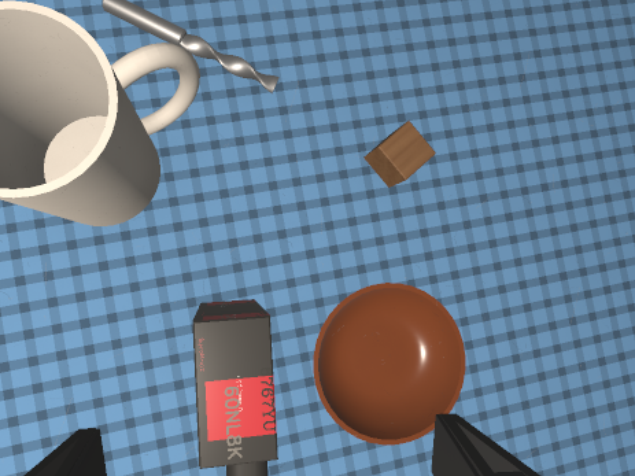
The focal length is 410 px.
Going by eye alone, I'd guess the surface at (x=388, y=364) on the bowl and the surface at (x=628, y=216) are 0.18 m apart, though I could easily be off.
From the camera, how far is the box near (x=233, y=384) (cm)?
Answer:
16.8 cm.
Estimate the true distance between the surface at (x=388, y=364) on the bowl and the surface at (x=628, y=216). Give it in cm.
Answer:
20.9 cm.
